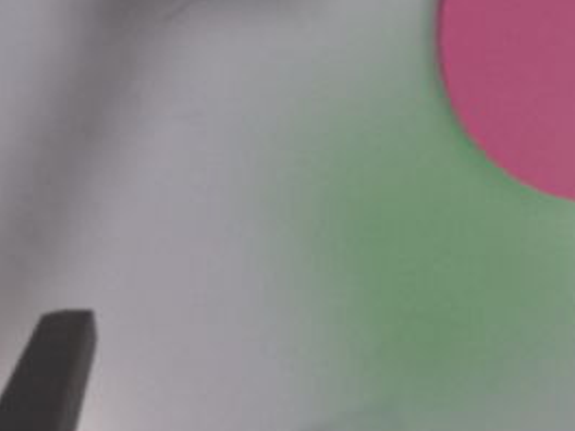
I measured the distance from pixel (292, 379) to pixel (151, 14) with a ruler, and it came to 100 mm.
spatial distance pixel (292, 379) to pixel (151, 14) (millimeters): 100
